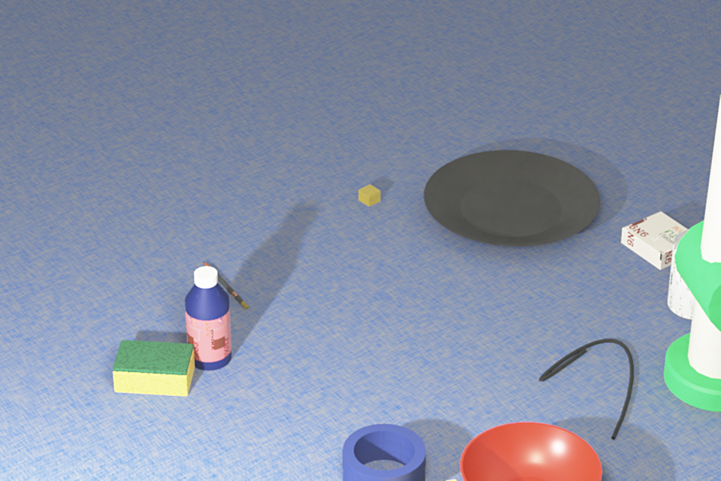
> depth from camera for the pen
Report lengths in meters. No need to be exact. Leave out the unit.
2.9
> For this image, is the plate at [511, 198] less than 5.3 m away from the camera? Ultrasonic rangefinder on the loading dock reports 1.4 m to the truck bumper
yes
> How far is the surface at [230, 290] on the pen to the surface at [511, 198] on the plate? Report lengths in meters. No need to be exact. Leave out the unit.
0.5
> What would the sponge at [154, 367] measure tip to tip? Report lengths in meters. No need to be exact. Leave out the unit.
0.1
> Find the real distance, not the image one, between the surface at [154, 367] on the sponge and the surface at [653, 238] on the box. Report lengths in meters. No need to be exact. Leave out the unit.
0.8
